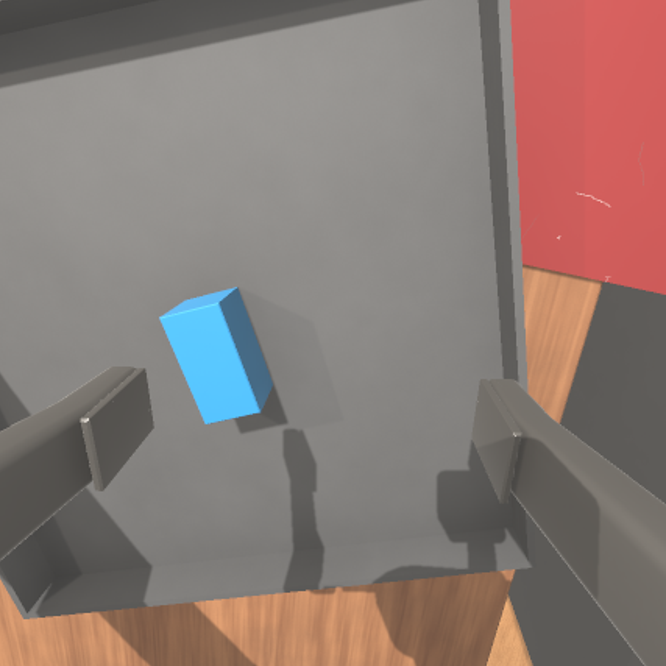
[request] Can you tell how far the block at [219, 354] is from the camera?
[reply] Along the camera's viewing axis, the block at [219, 354] is 186 millimeters out.
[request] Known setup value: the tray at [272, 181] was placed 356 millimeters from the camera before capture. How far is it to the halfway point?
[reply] Going by the figure you gave, it's 178 millimeters.
